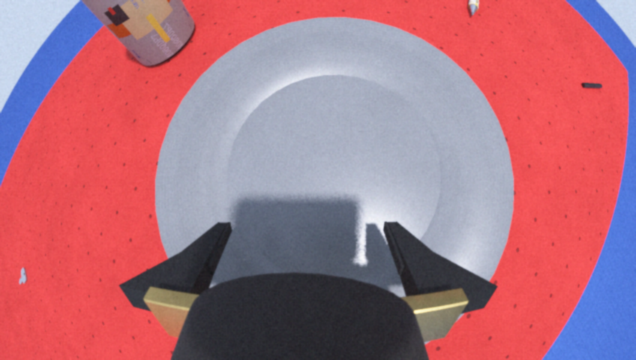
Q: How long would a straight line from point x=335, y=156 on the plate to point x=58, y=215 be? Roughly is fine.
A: 11 in
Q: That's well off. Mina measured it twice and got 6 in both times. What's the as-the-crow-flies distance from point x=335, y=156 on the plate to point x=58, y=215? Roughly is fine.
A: 6 in
